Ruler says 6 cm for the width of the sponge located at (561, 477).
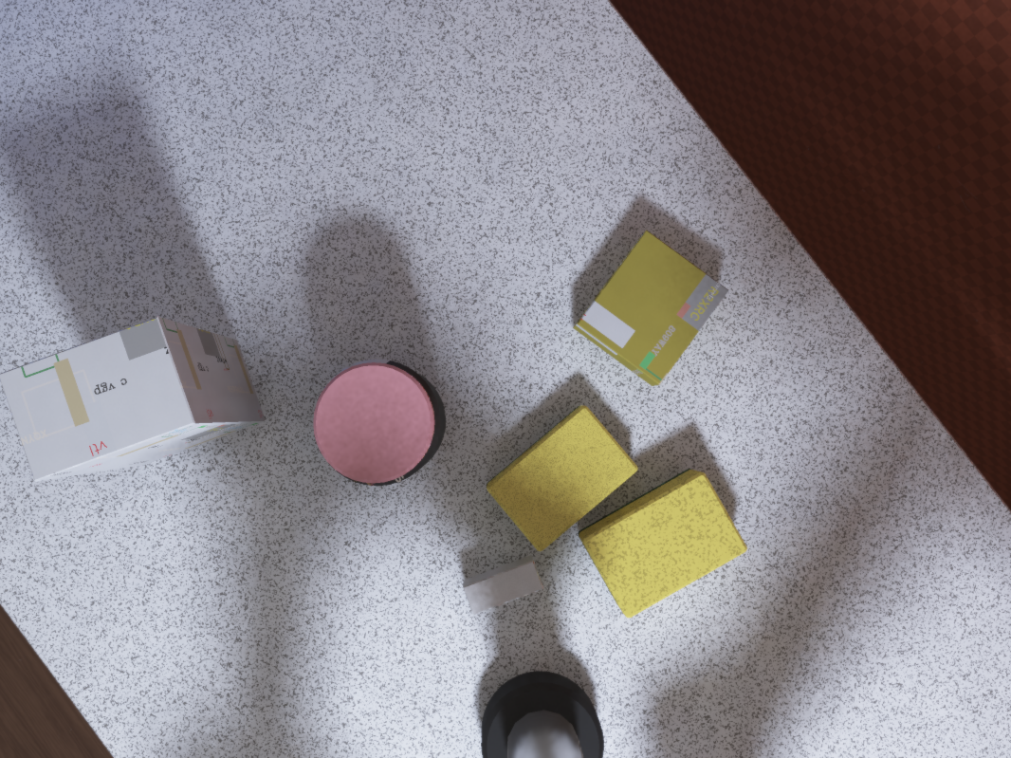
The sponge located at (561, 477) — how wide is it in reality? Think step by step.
True size = 6.0 cm, as given
Answer: 6.0 cm
